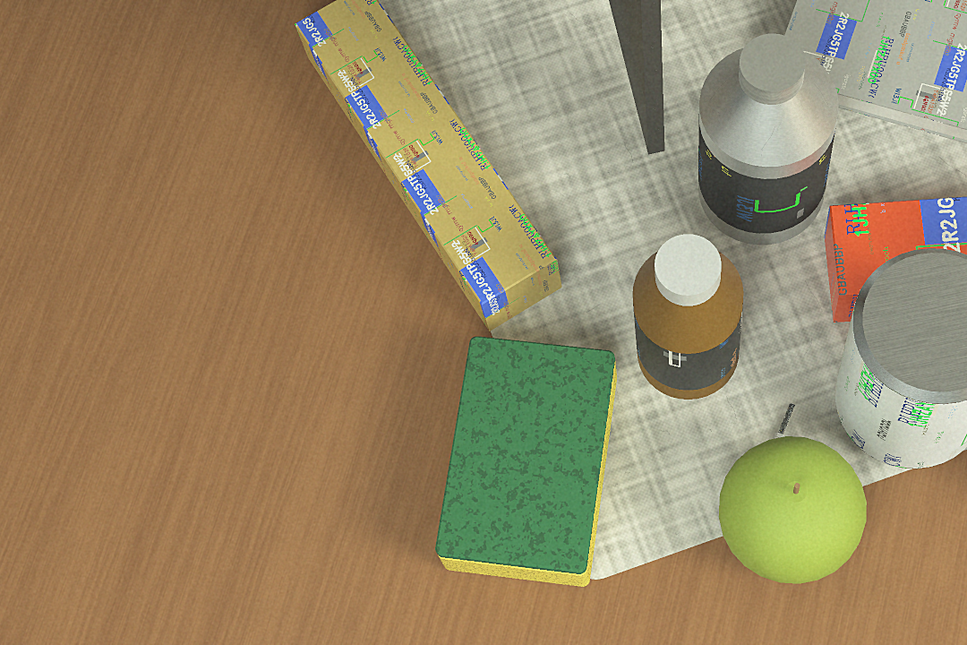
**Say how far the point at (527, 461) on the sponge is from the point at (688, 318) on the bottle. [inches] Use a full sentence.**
The straight-line distance between the point at (527, 461) on the sponge and the point at (688, 318) on the bottle is 4.3 in.

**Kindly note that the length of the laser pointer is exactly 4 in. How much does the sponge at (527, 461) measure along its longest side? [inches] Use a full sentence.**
Along its longest axis, the sponge at (527, 461) measures 4.6 in.

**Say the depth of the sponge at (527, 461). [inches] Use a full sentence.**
The camera sees the sponge at (527, 461) at a depth of 33.6 in.

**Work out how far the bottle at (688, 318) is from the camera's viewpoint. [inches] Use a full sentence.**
The scene depth at the bottle at (688, 318) is 31.9 in.

